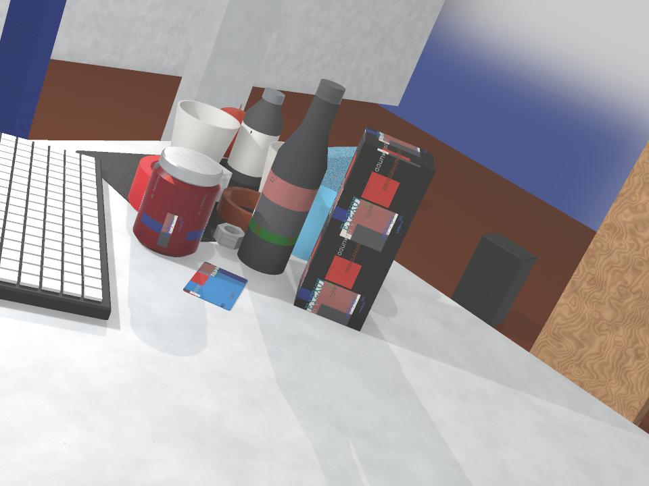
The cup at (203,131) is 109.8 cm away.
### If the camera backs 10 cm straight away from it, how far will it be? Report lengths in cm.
119.8 cm

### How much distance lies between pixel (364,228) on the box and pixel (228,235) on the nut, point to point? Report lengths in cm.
around 17.3 cm

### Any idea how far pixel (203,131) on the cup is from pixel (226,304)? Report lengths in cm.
around 30.6 cm

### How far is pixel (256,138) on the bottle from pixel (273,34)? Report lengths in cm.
around 384 cm

